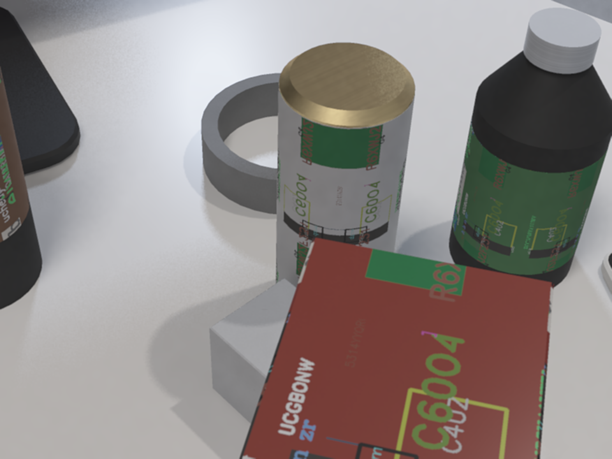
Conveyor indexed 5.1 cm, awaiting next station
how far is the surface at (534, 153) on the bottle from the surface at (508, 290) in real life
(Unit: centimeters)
19.1
